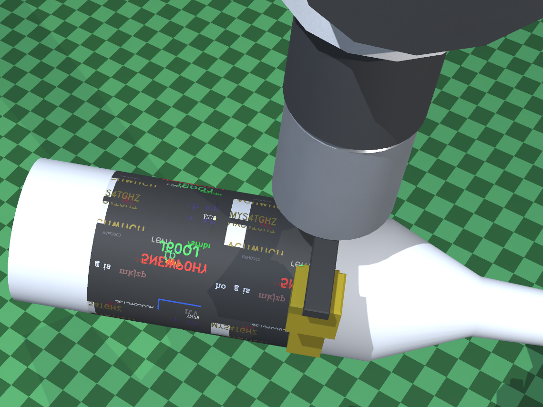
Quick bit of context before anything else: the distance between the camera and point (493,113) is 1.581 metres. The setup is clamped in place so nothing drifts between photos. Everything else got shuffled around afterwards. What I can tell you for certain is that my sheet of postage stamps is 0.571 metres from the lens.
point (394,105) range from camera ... 0.288 metres
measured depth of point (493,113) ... 1.581 metres
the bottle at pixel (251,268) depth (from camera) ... 0.368 metres
